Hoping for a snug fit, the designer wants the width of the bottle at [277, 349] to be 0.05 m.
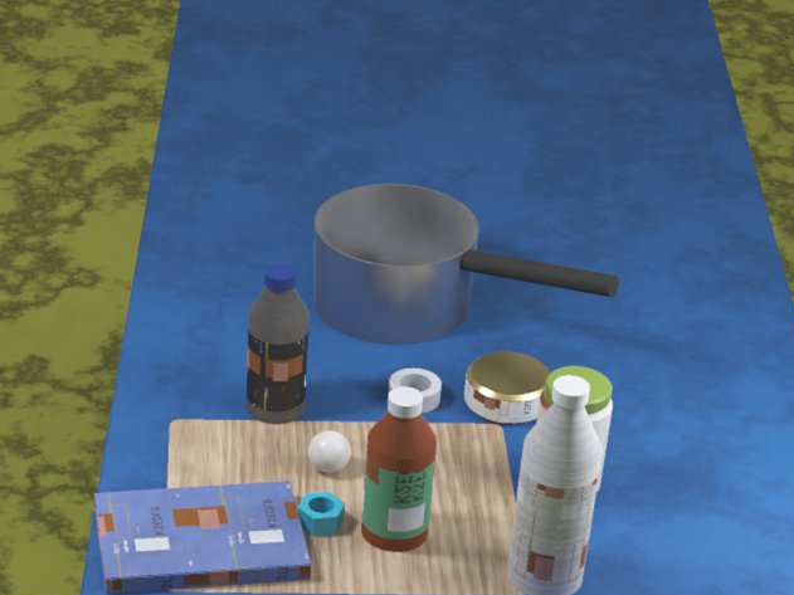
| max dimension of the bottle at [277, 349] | 0.16 m |
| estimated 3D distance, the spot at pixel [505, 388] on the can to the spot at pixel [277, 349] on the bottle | 0.23 m |
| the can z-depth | 2.11 m |
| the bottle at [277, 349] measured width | 0.06 m |
